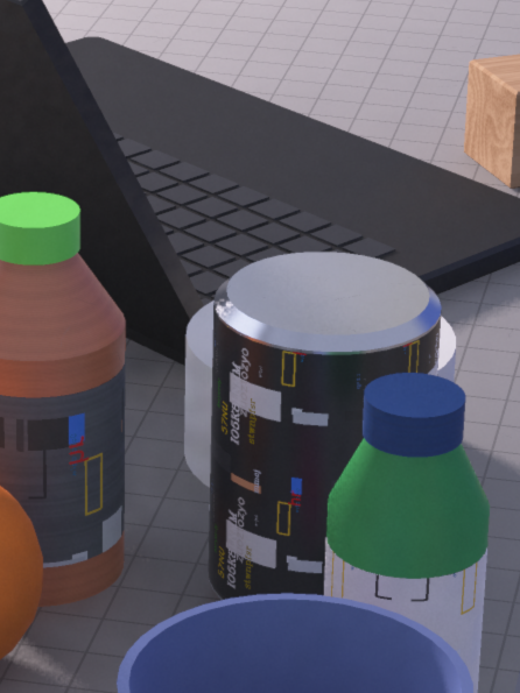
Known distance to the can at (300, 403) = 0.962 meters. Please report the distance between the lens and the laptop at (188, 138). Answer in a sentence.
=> That's 1.395 meters.
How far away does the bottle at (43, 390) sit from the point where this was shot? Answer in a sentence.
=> The camera is 0.981 meters from the bottle at (43, 390).
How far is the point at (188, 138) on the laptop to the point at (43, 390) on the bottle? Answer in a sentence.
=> It comes to 0.431 meters.
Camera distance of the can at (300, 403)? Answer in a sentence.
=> The stated value is 0.962 meters.
